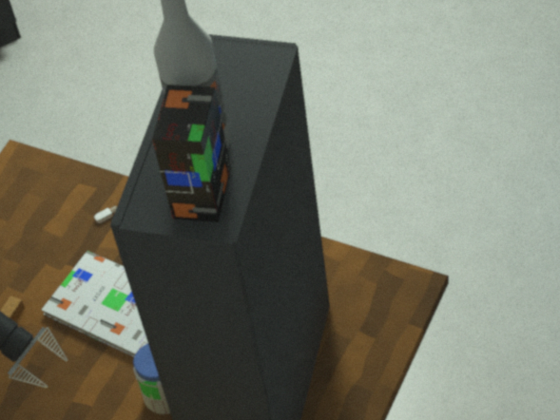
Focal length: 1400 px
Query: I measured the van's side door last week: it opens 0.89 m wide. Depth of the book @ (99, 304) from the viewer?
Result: 2.59 m
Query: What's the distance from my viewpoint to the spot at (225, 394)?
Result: 2.15 m
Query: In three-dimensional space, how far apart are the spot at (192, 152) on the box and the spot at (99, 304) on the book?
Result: 0.92 m
